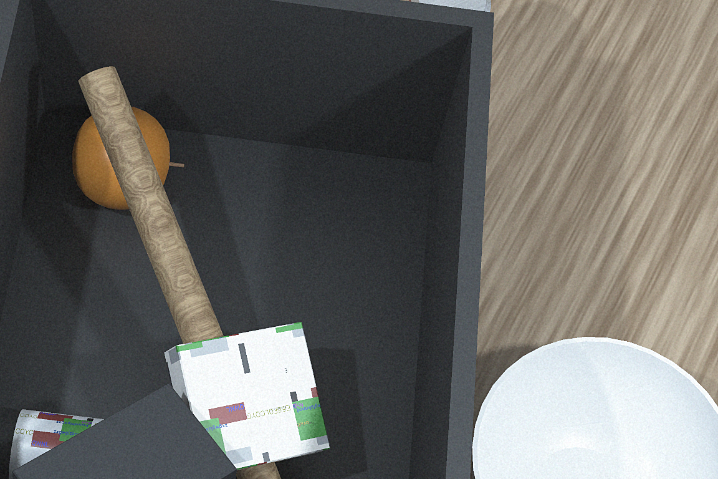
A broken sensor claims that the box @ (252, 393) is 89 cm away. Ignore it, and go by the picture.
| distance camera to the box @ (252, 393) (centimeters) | 93.1 |
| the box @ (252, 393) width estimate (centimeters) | 7.9 |
